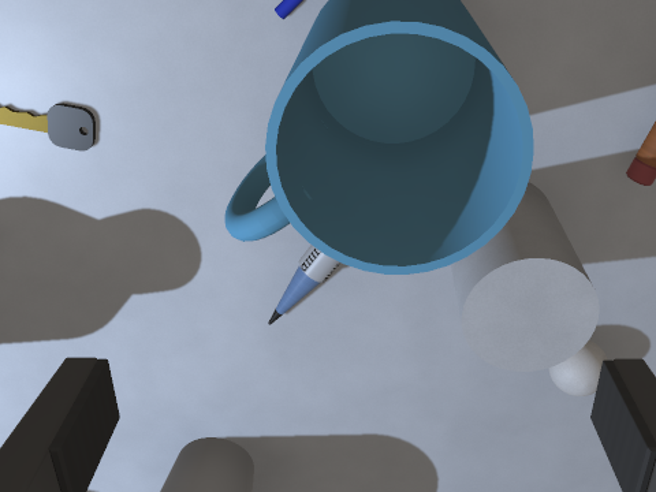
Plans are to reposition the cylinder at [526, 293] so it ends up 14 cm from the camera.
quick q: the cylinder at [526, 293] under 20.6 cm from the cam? No
